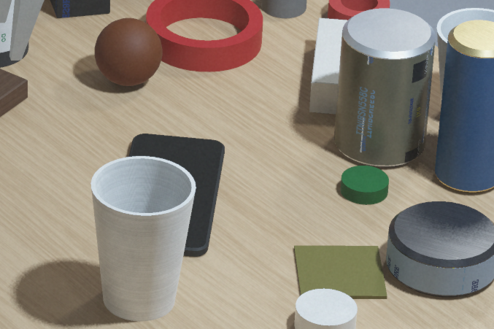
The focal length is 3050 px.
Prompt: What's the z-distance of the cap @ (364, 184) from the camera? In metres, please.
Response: 2.41 metres.

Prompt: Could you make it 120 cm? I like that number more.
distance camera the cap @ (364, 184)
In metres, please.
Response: 2.41 metres.

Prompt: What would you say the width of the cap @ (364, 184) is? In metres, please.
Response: 0.04 metres.

